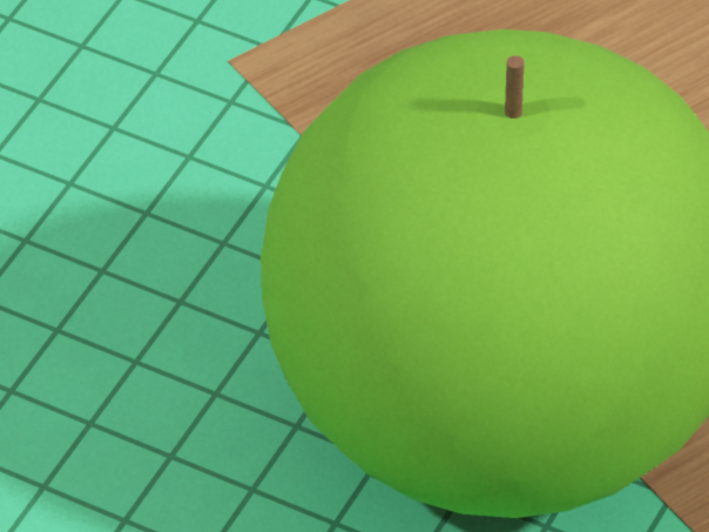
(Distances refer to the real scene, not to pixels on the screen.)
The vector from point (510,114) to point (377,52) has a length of 107 mm.
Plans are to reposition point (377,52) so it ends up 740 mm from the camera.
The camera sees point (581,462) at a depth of 605 mm.
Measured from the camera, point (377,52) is 706 mm away.
